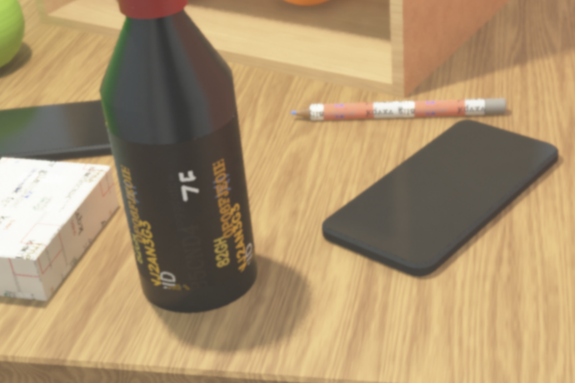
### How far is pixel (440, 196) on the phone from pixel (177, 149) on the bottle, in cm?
17.3

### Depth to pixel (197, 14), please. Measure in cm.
79.7

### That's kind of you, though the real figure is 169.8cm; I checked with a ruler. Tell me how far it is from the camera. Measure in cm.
169.8

